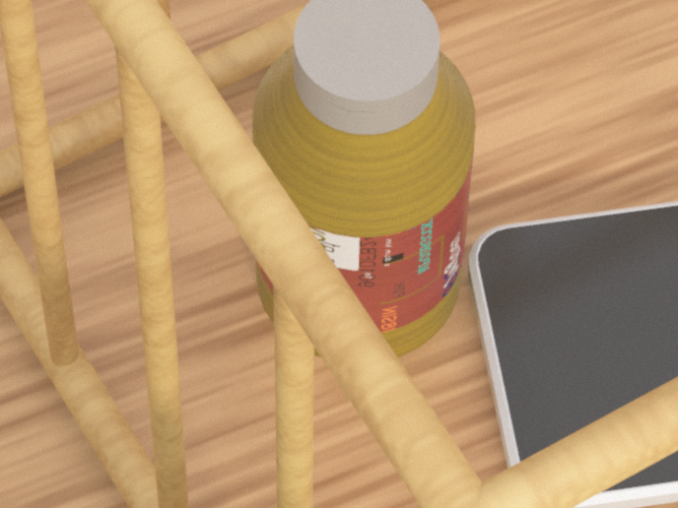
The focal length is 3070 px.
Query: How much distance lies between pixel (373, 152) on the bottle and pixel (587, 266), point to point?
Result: 3.6 inches
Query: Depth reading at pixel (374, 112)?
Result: 24.6 inches
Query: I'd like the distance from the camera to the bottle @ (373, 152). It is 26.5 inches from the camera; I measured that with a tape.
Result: 26.5 inches
